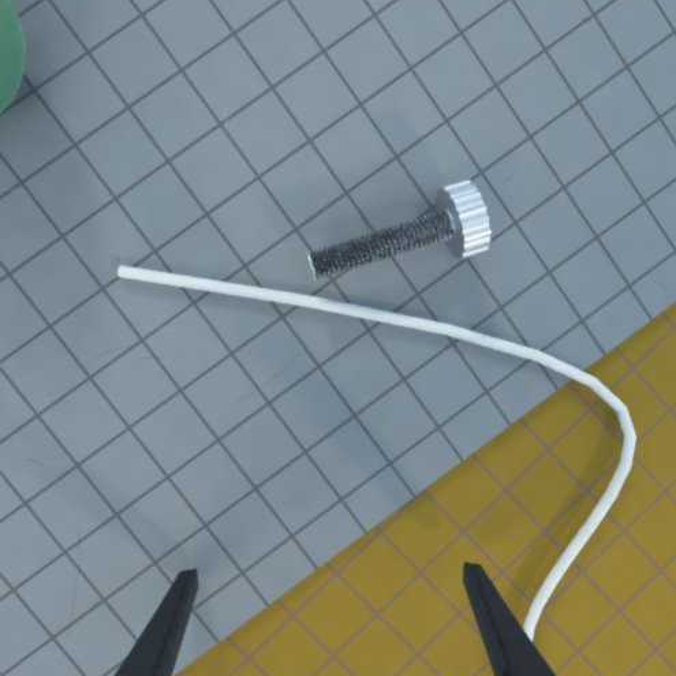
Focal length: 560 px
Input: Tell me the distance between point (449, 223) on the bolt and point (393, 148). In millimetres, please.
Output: ~28 mm.
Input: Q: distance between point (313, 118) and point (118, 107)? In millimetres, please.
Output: ~50 mm.
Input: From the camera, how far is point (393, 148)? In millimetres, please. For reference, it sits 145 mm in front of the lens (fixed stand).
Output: 145 mm.
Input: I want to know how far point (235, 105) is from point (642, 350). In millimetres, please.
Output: ~128 mm.
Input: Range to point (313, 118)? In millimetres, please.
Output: ~143 mm.
